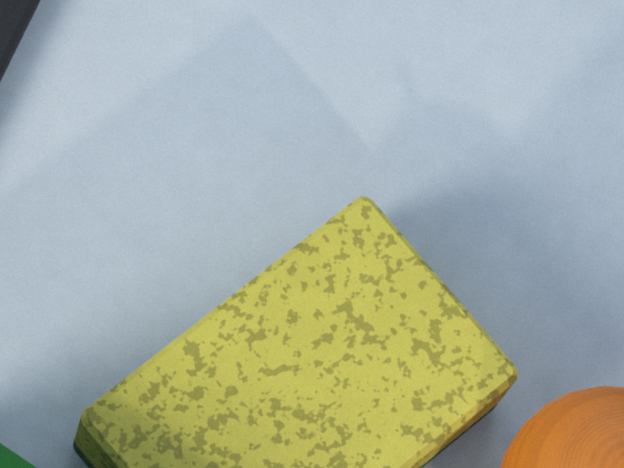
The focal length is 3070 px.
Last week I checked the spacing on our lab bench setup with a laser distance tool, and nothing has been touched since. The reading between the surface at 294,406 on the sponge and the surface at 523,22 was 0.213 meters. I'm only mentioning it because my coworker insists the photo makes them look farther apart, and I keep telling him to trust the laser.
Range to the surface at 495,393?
1.18 meters

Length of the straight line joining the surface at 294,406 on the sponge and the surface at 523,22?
0.213 meters

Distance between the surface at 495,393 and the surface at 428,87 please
0.149 meters

